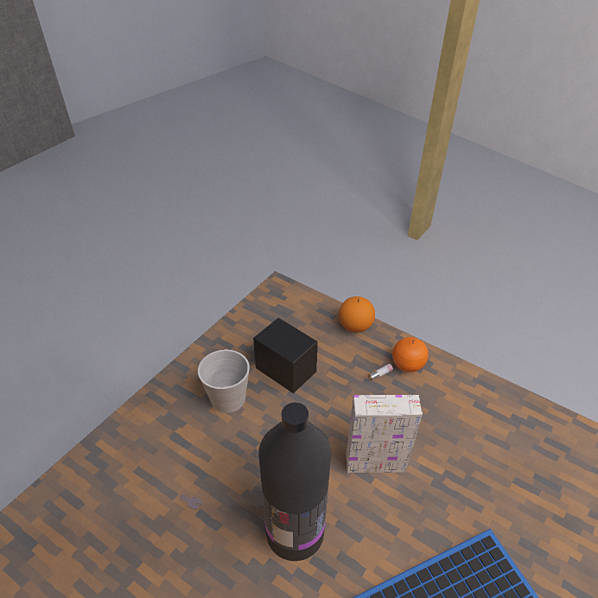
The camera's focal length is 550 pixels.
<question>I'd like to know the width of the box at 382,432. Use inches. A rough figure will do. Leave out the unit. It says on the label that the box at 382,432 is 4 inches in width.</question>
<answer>4</answer>
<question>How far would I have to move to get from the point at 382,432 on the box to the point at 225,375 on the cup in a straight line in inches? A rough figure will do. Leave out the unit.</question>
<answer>13</answer>
